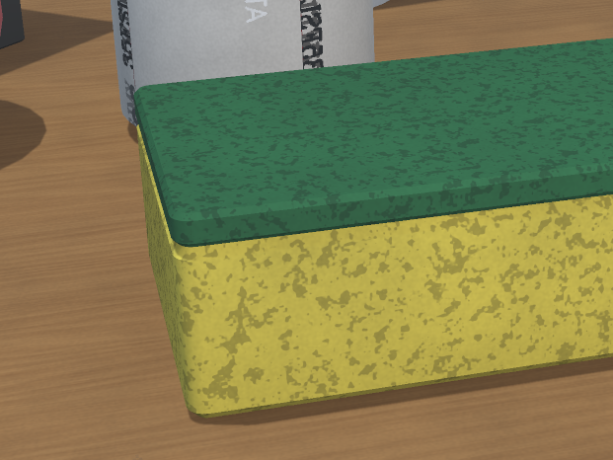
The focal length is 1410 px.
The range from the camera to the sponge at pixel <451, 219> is 236 millimeters.
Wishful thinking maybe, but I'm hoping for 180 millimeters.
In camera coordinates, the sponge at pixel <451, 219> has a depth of 236 millimeters.
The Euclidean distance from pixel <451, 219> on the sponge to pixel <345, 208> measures 19 millimeters.
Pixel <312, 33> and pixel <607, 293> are 125 millimeters apart.
